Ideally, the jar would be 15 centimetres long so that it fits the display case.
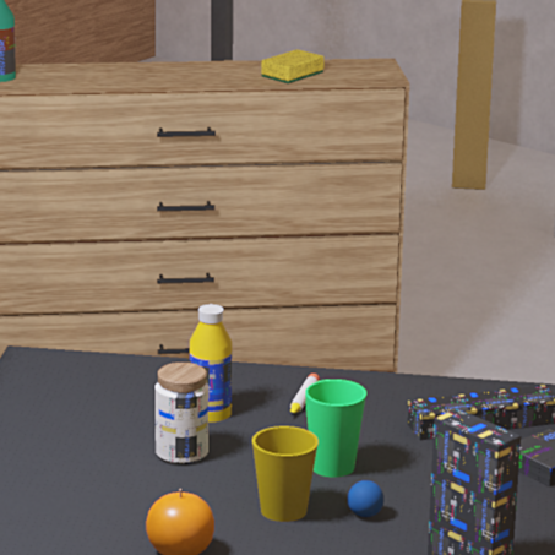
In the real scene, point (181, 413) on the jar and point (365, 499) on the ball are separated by 26 centimetres, point to point.
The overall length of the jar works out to 12 centimetres.
